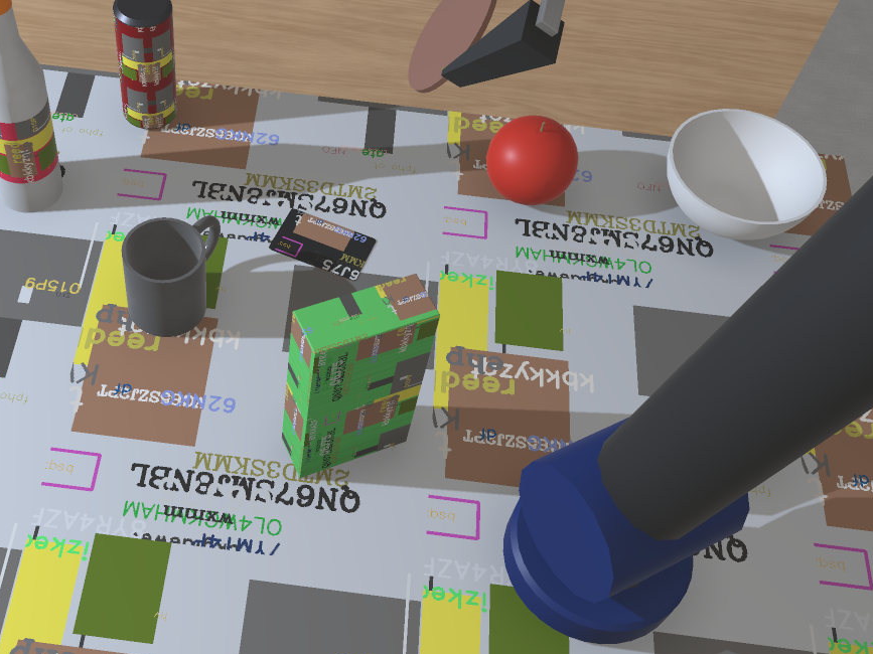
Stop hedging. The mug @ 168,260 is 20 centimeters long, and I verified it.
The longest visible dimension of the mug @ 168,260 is 20 centimeters.
